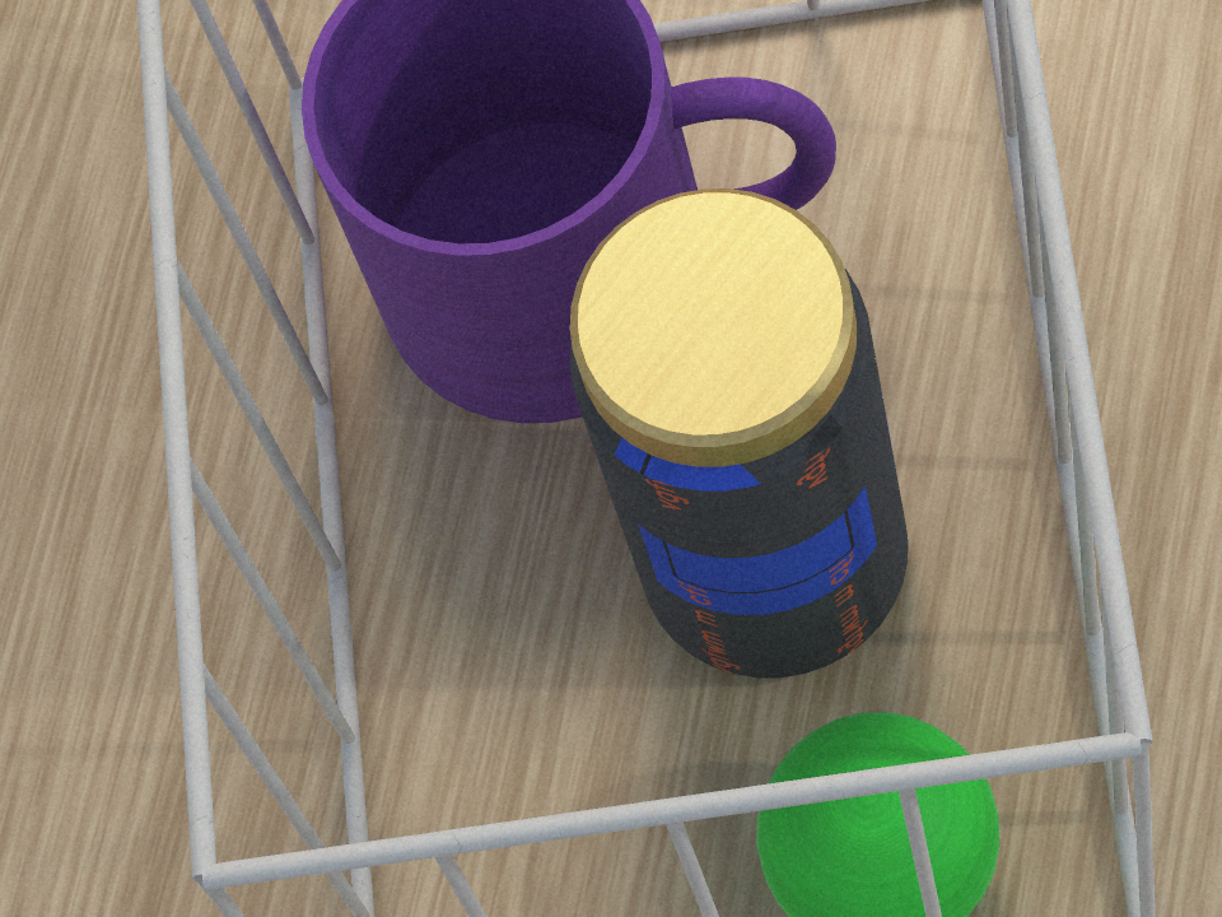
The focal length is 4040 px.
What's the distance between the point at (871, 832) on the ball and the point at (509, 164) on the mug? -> I get 9 in.
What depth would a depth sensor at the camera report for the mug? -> Depth: 41.4 in.
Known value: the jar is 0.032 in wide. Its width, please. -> I think there's been a mix-up: it looks like 2.6 in, not 0.032 in.
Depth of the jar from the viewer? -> Somewhere near 33.8 in.
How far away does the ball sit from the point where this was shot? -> 36 in, roughly.
